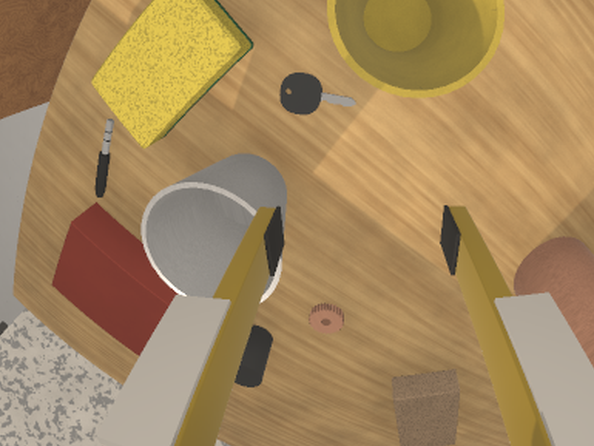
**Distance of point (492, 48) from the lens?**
~11.4 cm

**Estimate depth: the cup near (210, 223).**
~26.4 cm

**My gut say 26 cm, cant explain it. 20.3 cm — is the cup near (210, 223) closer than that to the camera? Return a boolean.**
False

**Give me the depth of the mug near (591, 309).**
~17.8 cm

